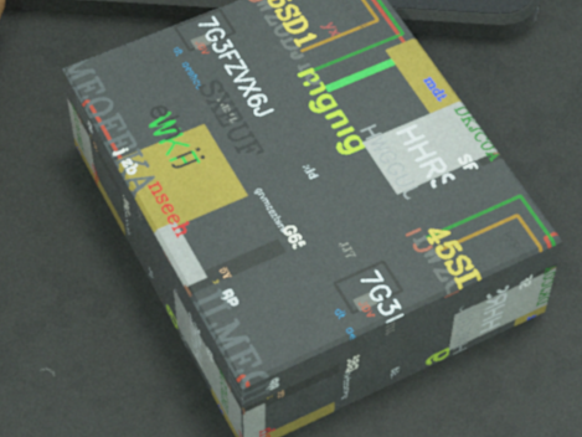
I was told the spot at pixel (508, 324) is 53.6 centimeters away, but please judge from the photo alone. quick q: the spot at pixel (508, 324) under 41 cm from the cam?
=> yep
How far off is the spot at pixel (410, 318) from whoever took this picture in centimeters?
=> 31.7
